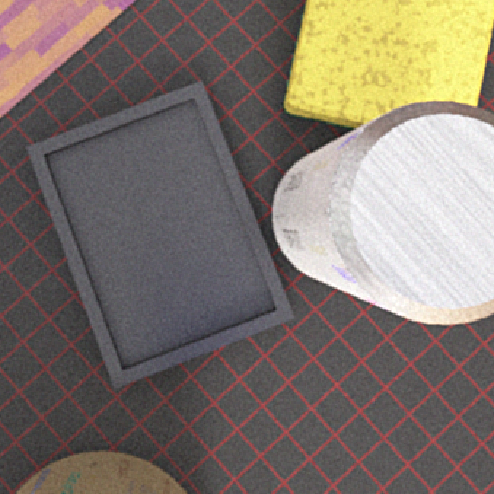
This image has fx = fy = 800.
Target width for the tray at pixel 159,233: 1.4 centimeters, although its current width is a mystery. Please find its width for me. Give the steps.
Depth ≈ 30.6 cm
Endpoints: (70, 267), (247, 199)
Span in the image = √((247 - 70)² + (267 - 199)²) = 190 px
Real span = depth · span in the image / focal length = 30.6 · 190 / 800 = 7.3 cm
